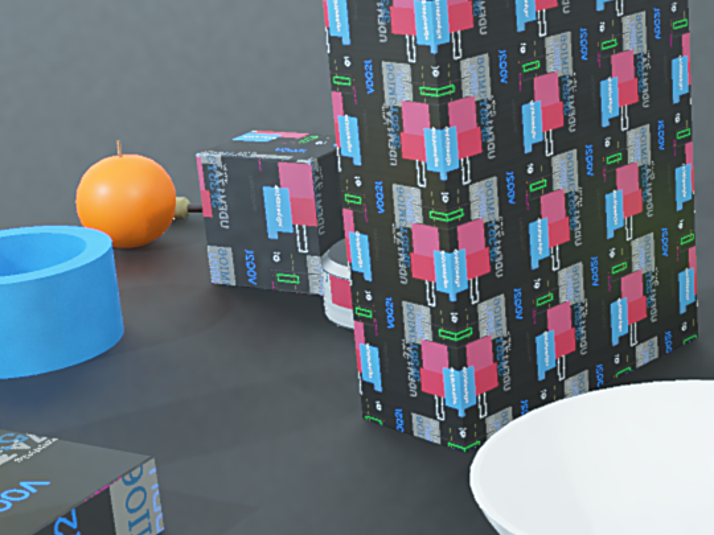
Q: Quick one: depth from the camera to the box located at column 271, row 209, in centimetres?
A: 89.5 cm.
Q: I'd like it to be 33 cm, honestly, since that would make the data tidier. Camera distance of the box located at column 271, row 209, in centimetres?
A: Estimated at 89.5 cm.
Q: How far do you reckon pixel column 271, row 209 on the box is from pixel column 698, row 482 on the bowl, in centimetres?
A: roughly 34.3 cm
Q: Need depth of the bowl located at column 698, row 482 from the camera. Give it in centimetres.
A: Around 62.1 cm.
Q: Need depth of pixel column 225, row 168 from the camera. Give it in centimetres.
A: It's about 90.3 cm away.
